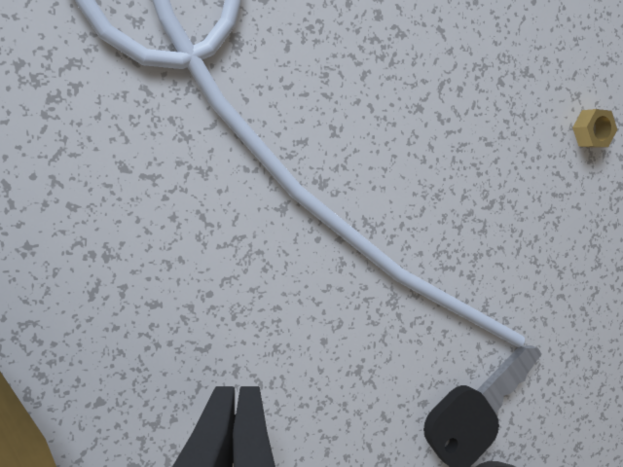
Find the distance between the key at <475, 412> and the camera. Roughly 16.3 cm.
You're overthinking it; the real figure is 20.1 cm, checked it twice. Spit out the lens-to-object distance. From what you told me, 20.1 cm.
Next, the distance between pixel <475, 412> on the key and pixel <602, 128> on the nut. 10.2 cm
